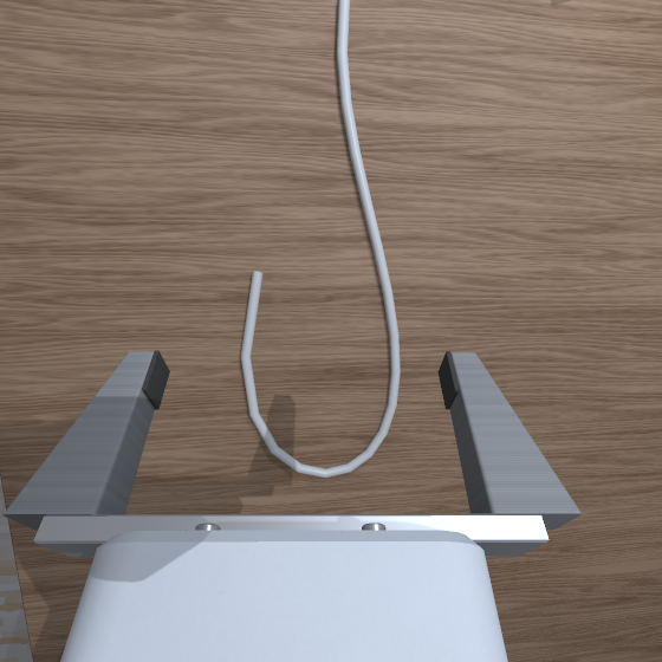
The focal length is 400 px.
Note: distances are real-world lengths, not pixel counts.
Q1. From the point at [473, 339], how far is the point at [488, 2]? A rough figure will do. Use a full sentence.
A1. The direct distance between the point at [473, 339] and the point at [488, 2] works out to 22 cm.

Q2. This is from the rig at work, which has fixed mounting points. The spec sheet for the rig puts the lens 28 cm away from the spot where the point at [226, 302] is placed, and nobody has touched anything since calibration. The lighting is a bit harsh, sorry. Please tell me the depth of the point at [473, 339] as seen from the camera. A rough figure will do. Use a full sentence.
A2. The point at [473, 339] sits 31 cm from the camera.

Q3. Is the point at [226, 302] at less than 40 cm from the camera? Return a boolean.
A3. True

